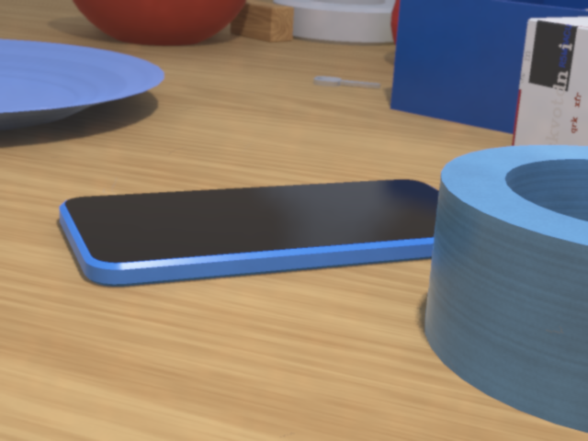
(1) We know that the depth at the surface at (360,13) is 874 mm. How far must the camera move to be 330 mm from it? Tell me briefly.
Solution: Going by the figure you gave, it's 544 mm.
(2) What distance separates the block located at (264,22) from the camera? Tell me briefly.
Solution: 873 mm.
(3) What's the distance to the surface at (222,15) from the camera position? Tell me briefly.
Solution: It's 801 mm away.
